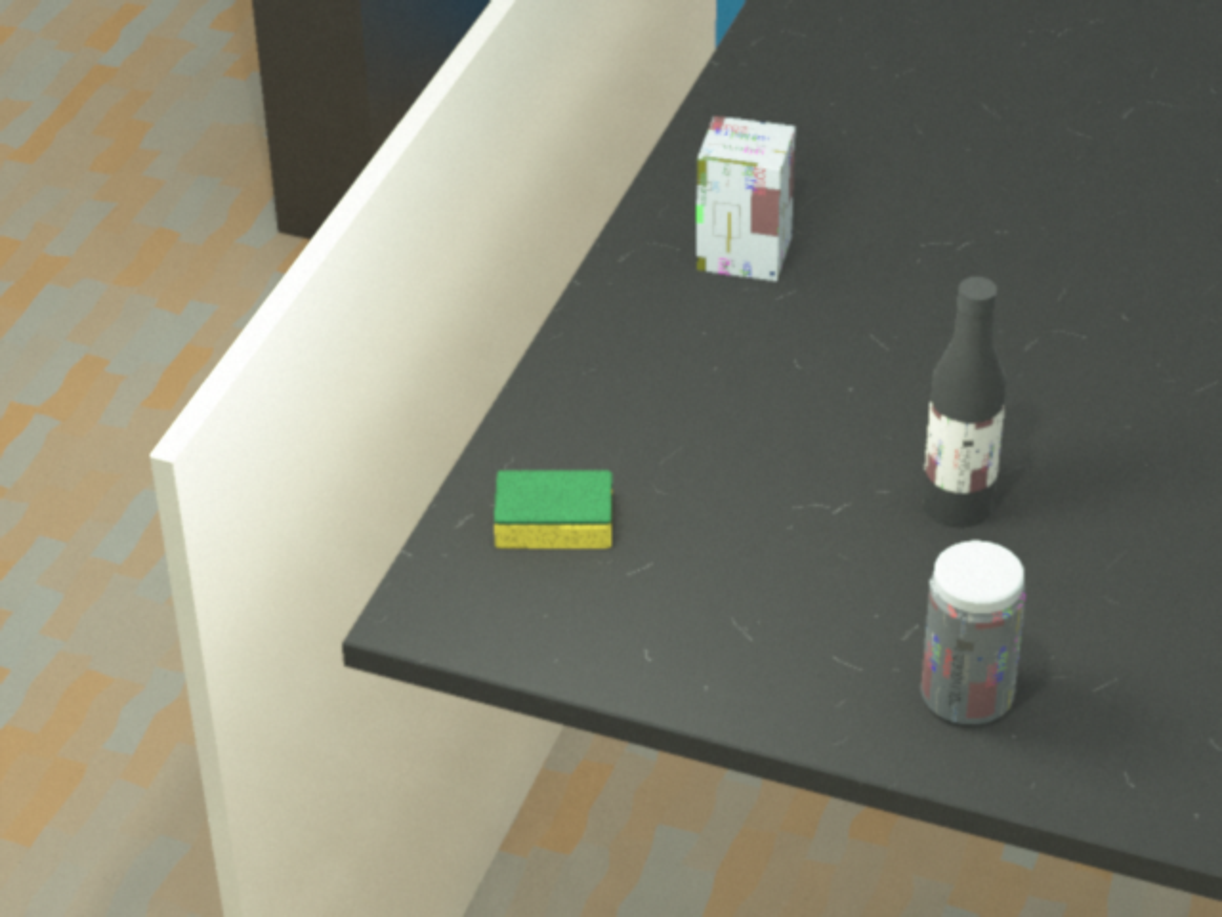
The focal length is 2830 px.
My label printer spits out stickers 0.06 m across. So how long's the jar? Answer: approximately 0.15 m
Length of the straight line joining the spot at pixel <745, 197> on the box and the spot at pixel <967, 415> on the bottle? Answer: approximately 0.39 m
